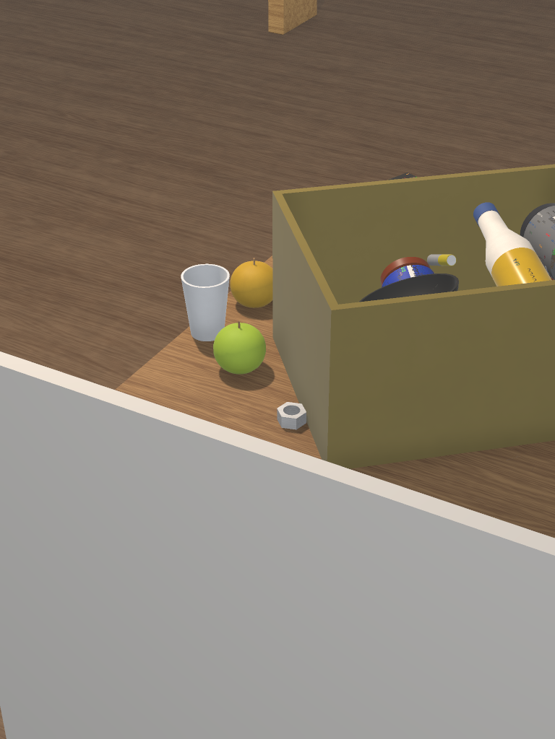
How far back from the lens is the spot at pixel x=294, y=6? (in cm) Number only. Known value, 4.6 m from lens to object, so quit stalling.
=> 460
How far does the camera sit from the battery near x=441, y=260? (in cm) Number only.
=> 151
